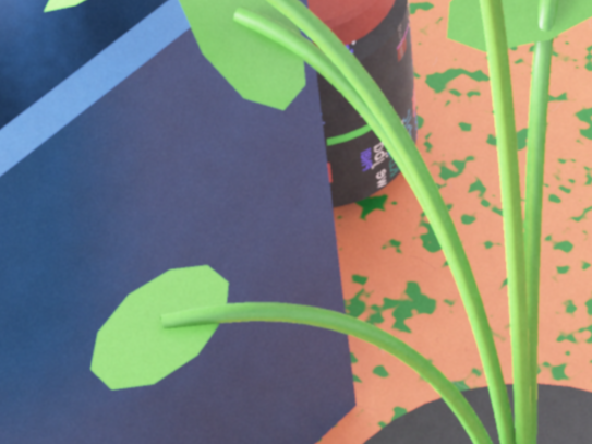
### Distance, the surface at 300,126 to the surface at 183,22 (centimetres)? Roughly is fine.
7

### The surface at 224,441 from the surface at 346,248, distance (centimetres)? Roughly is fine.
13

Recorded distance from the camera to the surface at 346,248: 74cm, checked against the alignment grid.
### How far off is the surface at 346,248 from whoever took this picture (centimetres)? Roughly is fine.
74

